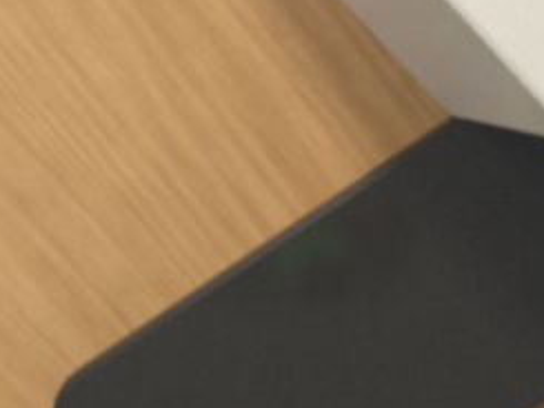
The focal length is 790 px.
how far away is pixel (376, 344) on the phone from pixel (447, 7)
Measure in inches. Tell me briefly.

Roughly 3.9 inches.

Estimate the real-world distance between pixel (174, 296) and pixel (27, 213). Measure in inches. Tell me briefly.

I get 1.5 inches.

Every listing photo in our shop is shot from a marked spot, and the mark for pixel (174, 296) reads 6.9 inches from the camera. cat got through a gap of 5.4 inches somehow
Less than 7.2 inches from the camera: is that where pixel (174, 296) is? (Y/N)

Y

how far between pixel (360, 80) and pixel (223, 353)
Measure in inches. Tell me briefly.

2.6 inches

